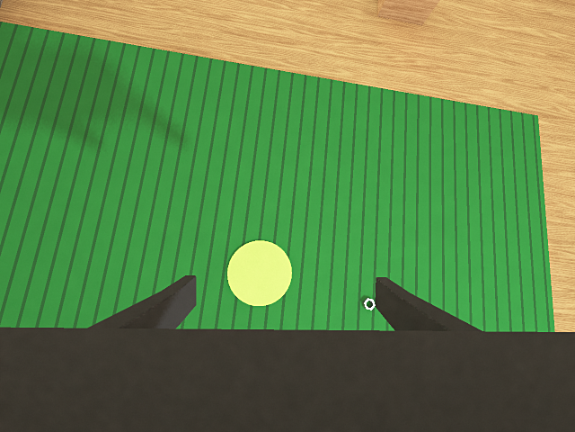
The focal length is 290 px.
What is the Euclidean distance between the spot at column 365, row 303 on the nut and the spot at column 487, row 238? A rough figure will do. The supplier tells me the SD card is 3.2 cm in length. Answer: Approx. 26 cm.
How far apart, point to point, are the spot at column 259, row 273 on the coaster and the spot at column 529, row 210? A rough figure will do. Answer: Approx. 50 cm.
